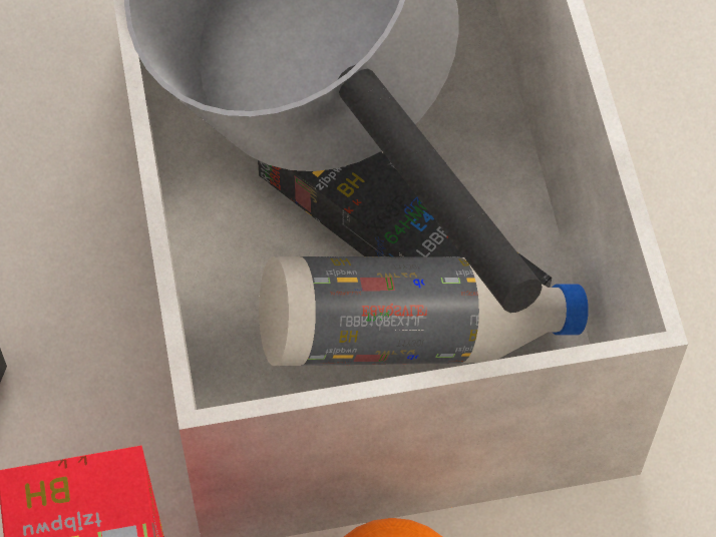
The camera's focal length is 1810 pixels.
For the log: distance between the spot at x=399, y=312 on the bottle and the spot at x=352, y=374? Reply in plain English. Close to 0.111 metres.
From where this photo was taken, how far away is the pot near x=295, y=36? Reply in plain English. Depth: 1.079 metres.
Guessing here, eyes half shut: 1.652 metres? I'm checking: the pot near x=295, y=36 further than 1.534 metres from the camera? No.
